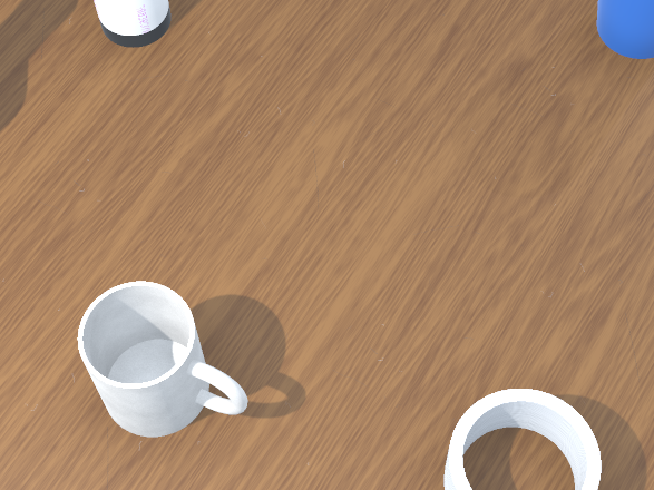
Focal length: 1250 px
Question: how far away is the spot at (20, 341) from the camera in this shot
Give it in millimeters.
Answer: 857 mm

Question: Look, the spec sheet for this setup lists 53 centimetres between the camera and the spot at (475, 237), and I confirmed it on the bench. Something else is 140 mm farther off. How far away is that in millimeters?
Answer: 670 mm

